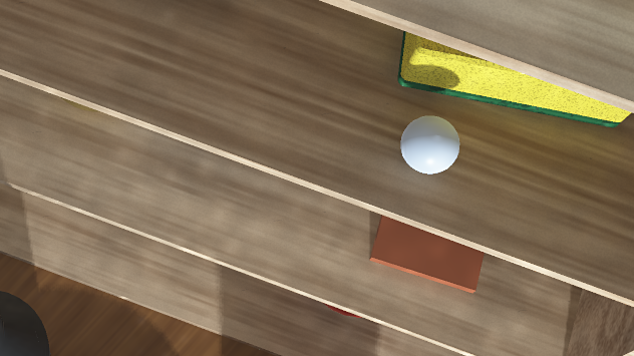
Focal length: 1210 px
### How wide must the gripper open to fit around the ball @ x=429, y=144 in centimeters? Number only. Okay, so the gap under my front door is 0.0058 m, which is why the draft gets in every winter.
2.7

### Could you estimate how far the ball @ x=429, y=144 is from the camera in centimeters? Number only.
56.6

